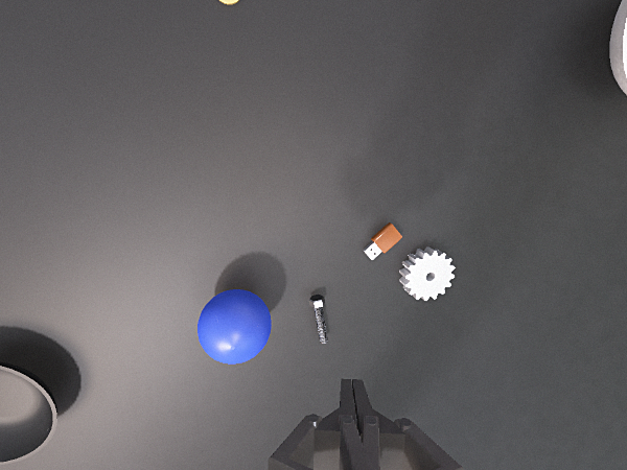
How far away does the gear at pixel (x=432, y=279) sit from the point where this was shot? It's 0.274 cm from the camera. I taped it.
Roughly 0.274 m. The 0.274 cm figure must have the wrong number or unit.
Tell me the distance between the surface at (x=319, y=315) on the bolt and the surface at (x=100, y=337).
0.187 m
